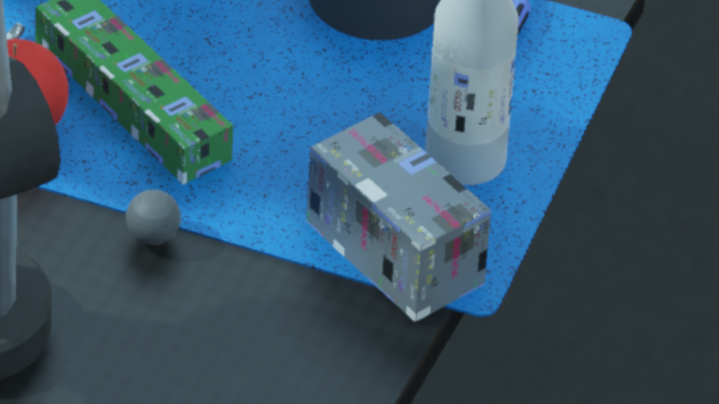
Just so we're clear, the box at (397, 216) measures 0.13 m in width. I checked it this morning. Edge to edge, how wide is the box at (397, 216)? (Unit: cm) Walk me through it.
Physical span ≈ 13.0 cm, as given
No estimate is needed, so the answer is 13.0 cm.
